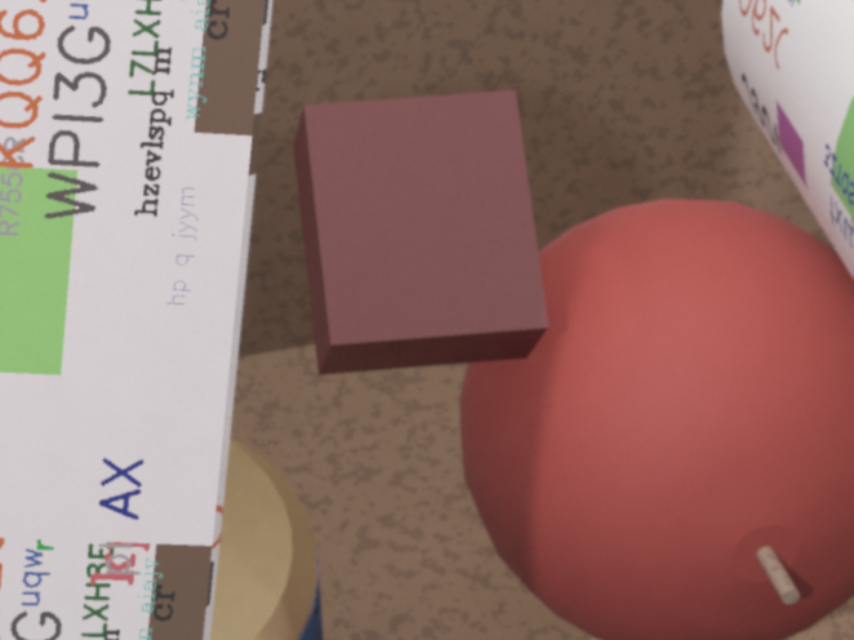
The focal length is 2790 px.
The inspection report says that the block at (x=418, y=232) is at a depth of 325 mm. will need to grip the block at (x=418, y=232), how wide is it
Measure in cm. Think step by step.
Distance from the camera: about 32.5 cm, as given
Edge pixels: (305, 243), (533, 219)
Span in the image = sqrt((533 - 305)^2 + (243 - 219)^2) = 229 px
Actual span = distance from the camera * span in the image / focal length = 32.5 * 229 / 2790 = 2.7 cm
